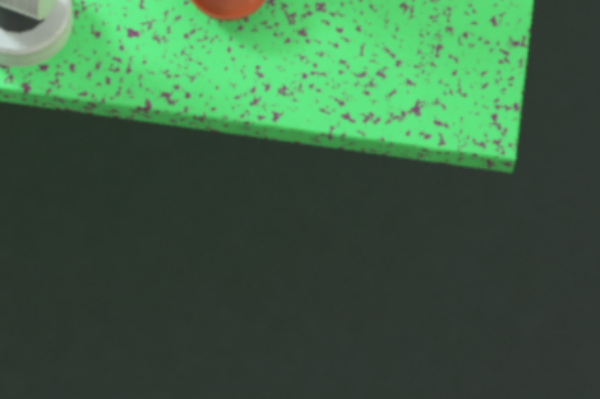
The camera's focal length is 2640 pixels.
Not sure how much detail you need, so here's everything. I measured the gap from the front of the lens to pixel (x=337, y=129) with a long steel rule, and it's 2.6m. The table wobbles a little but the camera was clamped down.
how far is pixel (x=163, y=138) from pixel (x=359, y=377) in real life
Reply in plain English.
From pixel (x=359, y=377) to pixel (x=163, y=138) it is 0.4m.
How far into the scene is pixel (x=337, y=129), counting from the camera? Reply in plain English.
Seen from the camera, pixel (x=337, y=129) lies at a depth of 2.6m.
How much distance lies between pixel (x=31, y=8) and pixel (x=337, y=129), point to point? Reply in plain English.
Straight-line distance, pixel (x=31, y=8) to pixel (x=337, y=129): 0.33m.
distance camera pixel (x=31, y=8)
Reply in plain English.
The scene depth at pixel (x=31, y=8) is 2.51m.
